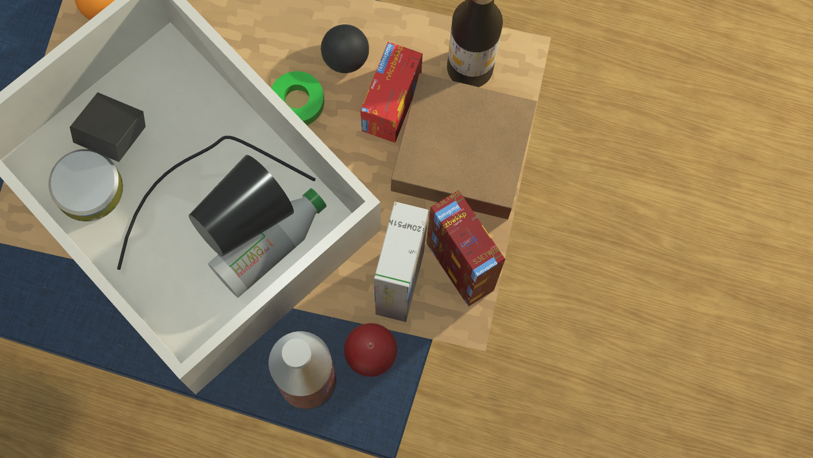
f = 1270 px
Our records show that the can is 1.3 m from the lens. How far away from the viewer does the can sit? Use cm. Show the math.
Distance from the camera = 130.0 cm (from the question)
No estimate is needed, so the answer is 130.0 cm.
